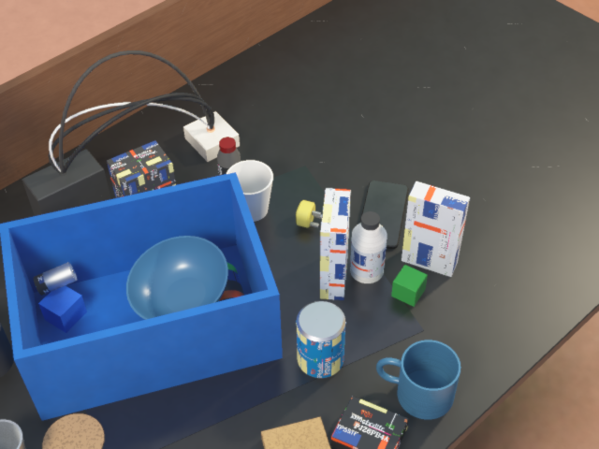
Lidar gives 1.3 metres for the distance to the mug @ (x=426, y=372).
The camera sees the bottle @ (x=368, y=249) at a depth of 1.35 metres.
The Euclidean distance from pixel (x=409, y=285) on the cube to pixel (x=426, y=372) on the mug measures 0.13 metres.
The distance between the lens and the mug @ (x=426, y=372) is 1.3 metres.
